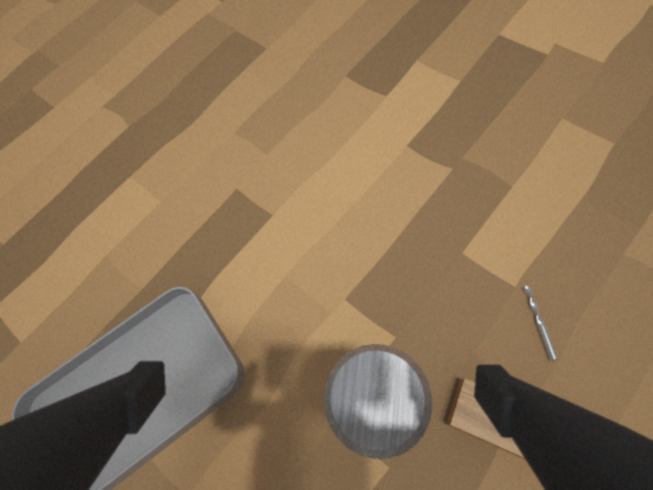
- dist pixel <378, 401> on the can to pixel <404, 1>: 47 cm
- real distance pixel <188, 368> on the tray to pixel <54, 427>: 29 cm
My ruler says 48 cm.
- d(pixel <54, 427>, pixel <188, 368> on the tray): 48 cm
